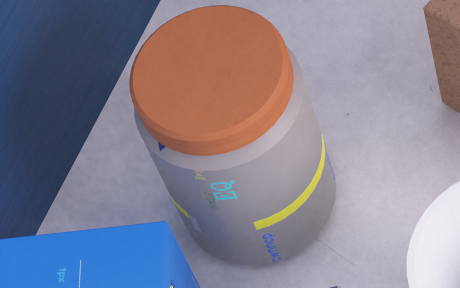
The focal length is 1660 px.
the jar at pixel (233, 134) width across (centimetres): 7.1
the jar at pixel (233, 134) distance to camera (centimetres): 65.5
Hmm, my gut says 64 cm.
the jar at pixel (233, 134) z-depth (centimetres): 65.5
